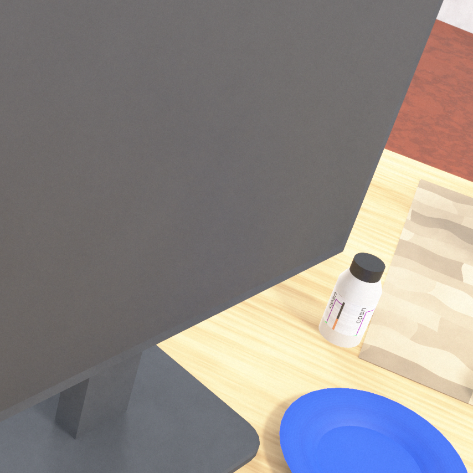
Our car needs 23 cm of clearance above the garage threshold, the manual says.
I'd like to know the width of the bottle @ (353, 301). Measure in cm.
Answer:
4.2
